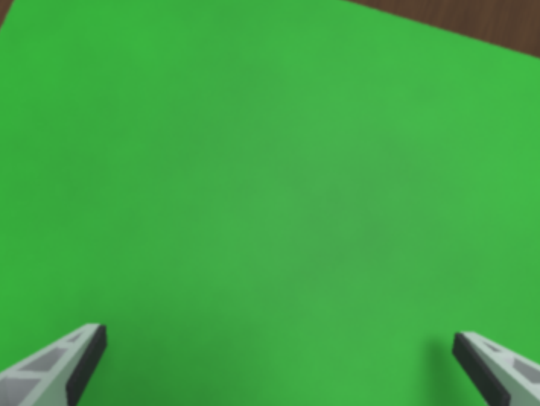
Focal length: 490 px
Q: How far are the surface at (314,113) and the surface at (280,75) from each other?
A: about 1.9 cm
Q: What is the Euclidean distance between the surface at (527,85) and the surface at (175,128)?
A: about 12.6 cm
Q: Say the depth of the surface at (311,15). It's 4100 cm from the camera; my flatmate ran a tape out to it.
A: That 4100 cm doesn't fit this picture. I'd estimate 18.4 cm.
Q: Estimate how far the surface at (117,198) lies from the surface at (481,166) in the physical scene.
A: about 12.7 cm
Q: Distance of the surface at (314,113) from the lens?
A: about 17.7 cm
